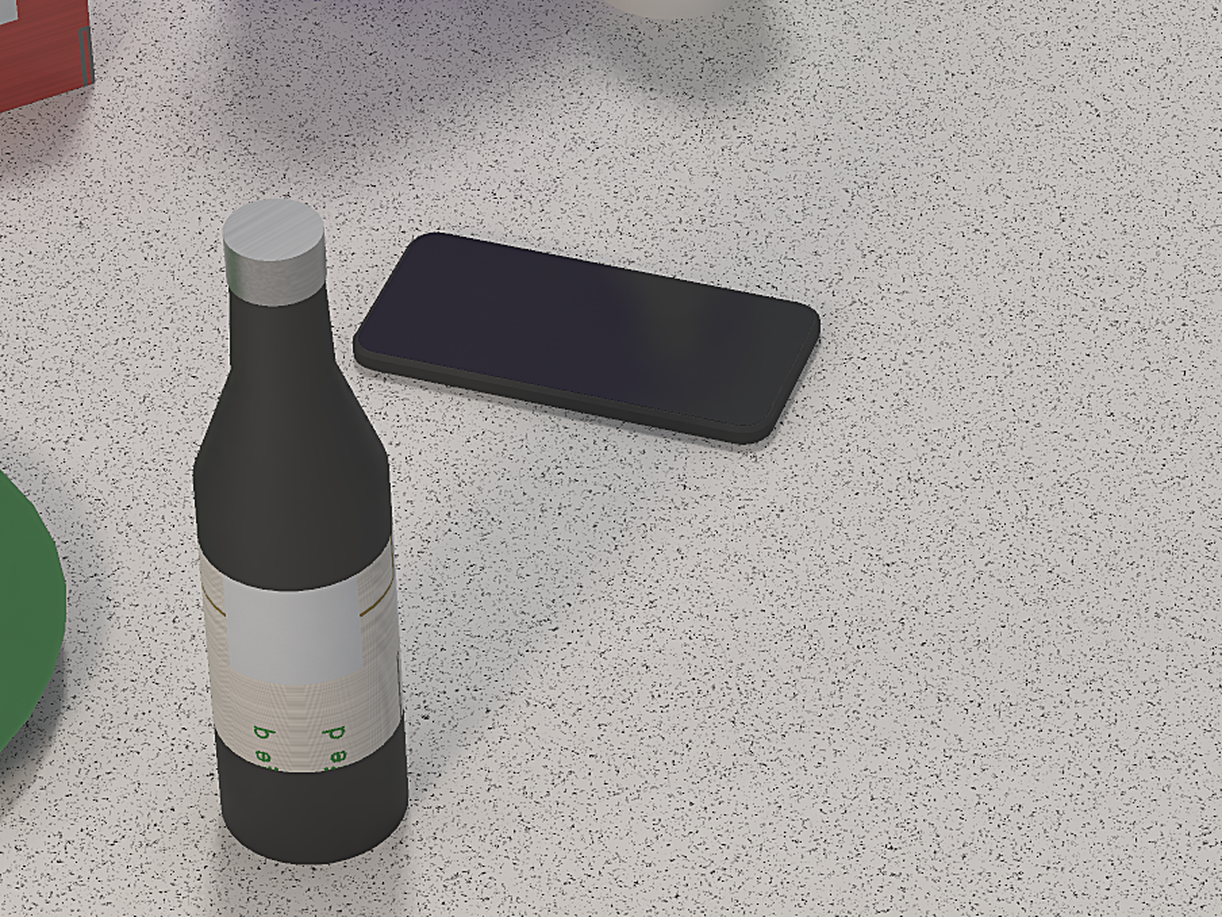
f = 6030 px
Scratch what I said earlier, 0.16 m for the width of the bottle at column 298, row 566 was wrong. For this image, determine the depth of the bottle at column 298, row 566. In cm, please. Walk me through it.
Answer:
Actual size ≈ 6.0 cm
Edges: (197, 539), (392, 523)
Size in the image = √((392 − 197)² + (539 − 523)²) = 196 px
Distance from the camera = focal length × actual size / size in the image = 6030 × 6.0 / 196 = 184.6 cm
